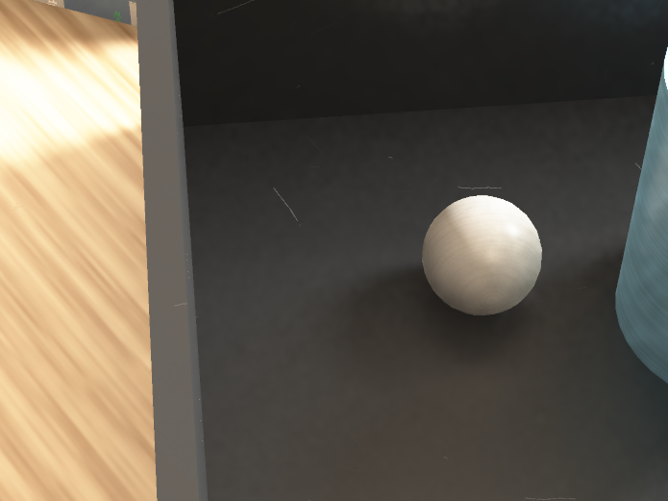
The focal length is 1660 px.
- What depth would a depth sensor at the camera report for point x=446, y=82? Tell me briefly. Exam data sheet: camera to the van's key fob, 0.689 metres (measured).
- Its depth is about 0.619 metres.
